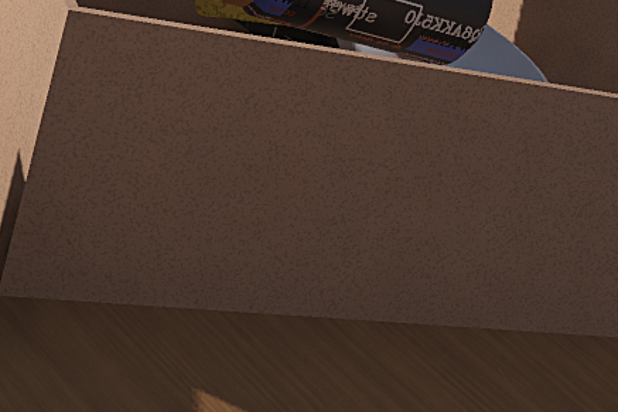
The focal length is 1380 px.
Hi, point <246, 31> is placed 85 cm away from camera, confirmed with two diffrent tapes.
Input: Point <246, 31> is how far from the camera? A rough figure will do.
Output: 85 cm.
